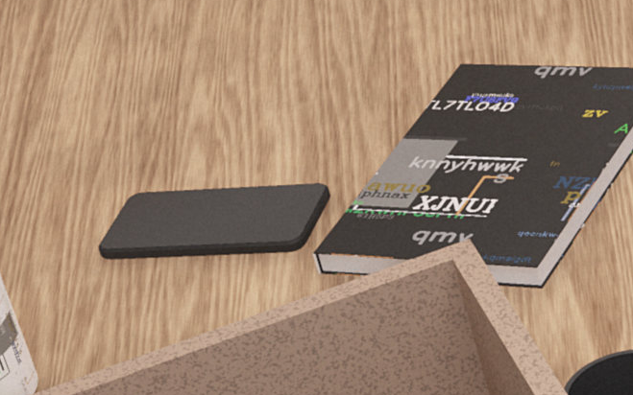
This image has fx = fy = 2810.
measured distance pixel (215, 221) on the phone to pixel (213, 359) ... 0.3 metres
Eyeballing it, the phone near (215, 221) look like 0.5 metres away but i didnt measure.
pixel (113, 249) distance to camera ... 1.8 metres
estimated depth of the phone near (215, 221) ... 1.8 metres
